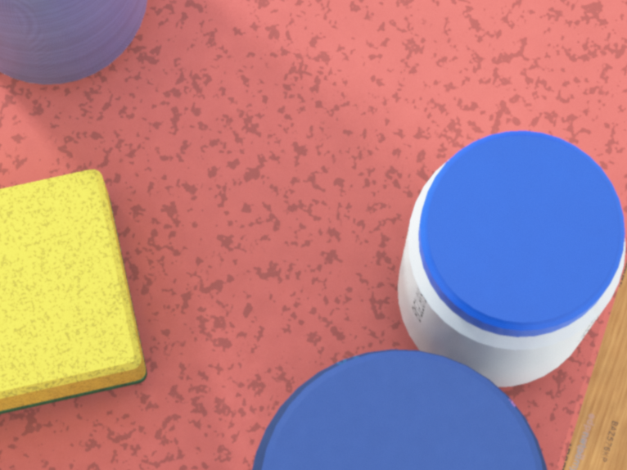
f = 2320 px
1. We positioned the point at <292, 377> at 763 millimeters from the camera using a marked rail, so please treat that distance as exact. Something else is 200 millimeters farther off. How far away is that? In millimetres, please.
963 millimeters
